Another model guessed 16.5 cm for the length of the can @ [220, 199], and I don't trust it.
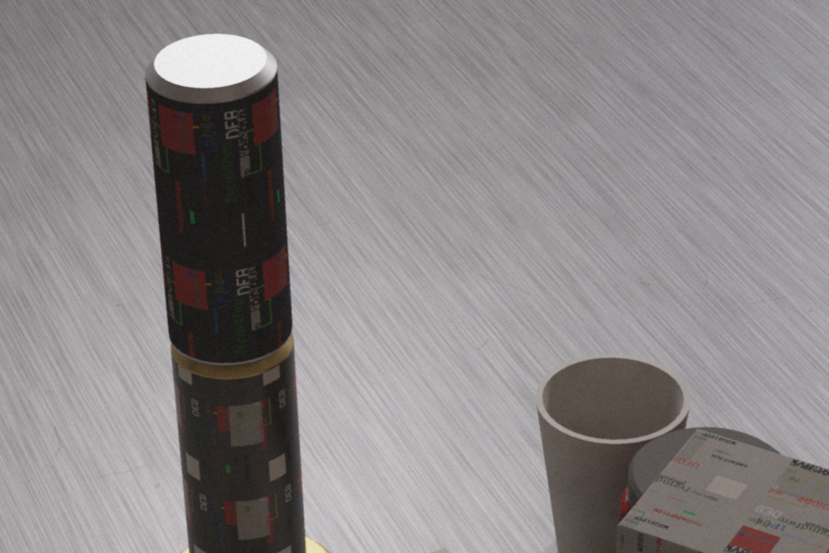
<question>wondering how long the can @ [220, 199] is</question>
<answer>14 cm</answer>
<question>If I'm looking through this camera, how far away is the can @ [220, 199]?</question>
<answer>105 cm</answer>
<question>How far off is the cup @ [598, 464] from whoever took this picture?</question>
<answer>118.7 cm</answer>
